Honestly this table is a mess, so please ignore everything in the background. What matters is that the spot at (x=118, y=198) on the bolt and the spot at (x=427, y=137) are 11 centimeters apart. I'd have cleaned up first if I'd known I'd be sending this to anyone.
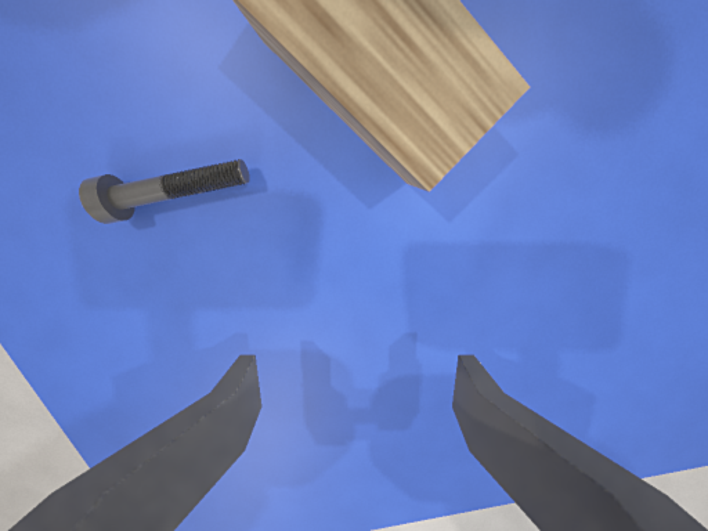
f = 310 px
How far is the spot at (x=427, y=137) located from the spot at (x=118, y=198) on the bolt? 11 centimeters
